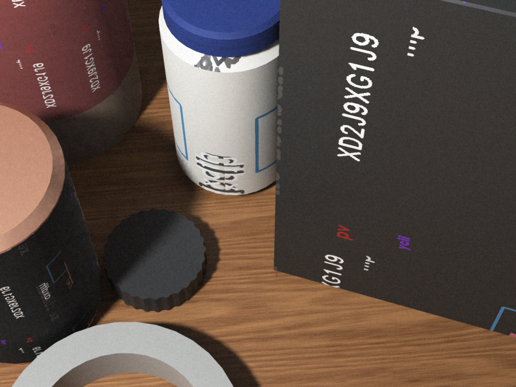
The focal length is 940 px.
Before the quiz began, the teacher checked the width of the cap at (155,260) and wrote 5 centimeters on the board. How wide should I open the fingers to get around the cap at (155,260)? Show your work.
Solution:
Physical size ≈ 5.0 cm (given)
So the width is 5.0 cm.
